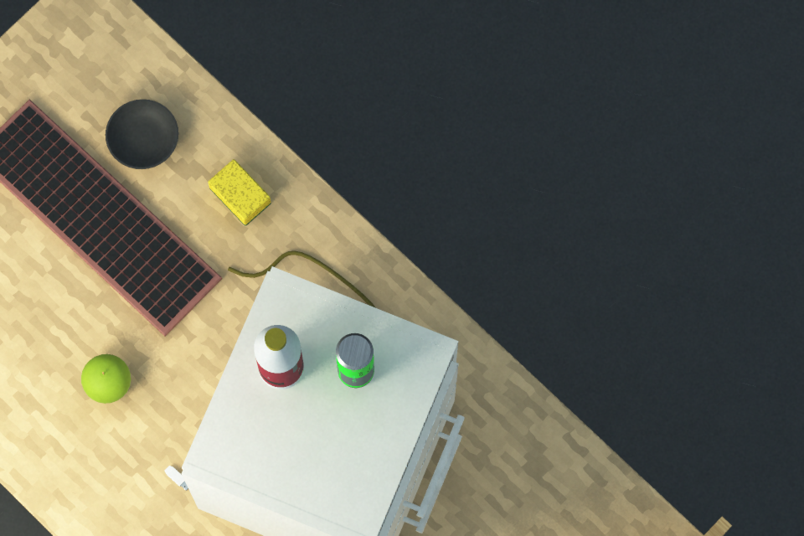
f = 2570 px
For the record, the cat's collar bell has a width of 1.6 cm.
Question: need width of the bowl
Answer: Around 12 cm

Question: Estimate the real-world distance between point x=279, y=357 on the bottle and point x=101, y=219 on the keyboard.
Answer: Around 65 cm

